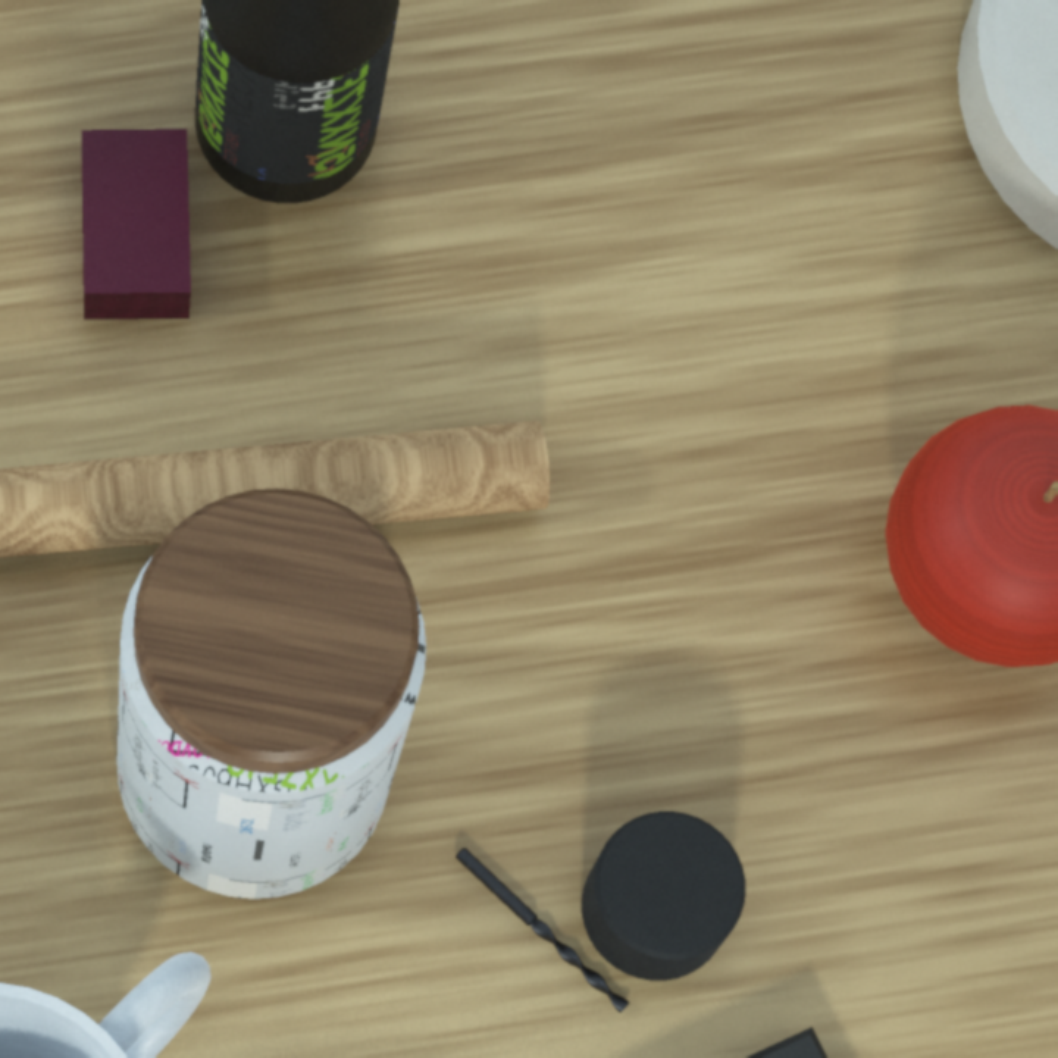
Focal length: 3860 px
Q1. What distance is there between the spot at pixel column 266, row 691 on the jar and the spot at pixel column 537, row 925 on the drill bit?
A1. roughly 164 millimeters

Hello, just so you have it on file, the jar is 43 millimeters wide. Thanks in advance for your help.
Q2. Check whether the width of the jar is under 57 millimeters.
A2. Yes

